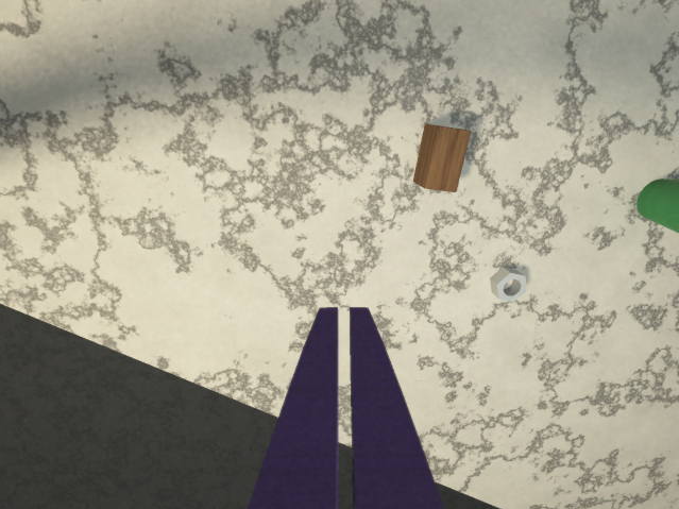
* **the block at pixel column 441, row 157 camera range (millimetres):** 424
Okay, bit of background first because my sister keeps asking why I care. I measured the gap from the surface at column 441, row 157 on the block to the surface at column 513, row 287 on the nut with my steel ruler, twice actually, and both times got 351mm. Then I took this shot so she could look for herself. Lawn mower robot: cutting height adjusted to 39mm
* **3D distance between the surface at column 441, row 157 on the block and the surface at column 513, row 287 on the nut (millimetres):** 351
